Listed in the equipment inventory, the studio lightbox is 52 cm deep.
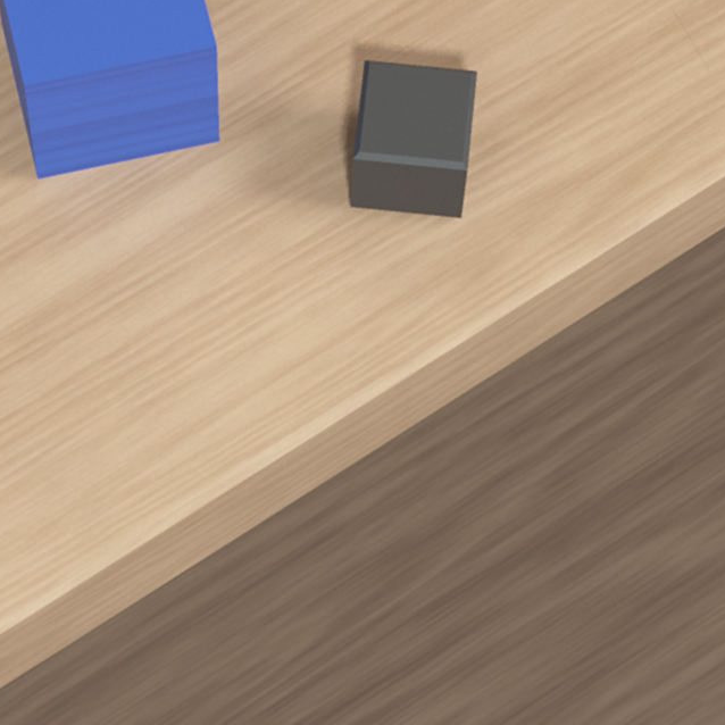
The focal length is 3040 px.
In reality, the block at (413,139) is 2.1 cm wide.
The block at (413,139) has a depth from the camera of 55.9 cm.
